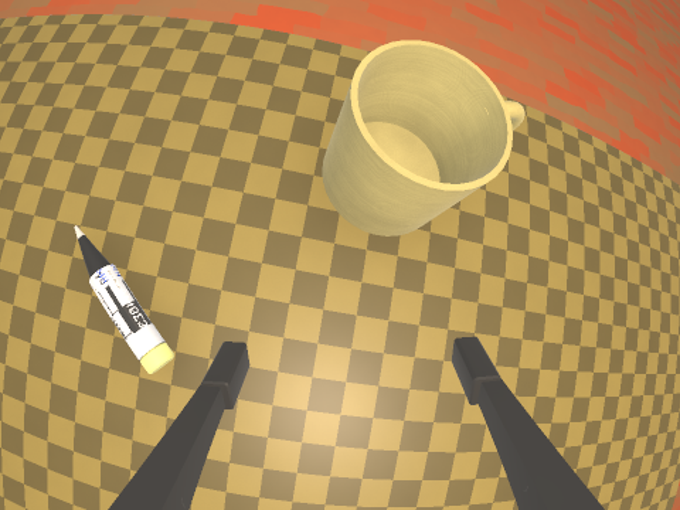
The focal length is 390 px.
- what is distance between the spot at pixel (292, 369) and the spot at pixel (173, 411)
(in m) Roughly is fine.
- 0.07 metres
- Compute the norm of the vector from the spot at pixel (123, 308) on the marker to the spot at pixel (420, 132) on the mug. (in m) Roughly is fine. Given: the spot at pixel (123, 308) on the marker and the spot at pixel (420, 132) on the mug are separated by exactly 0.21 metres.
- 0.21 metres
